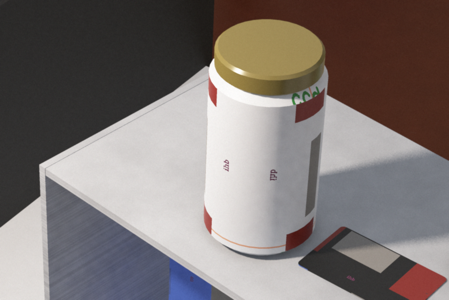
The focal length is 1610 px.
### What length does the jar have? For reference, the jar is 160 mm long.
160 mm

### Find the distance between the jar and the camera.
1039 mm

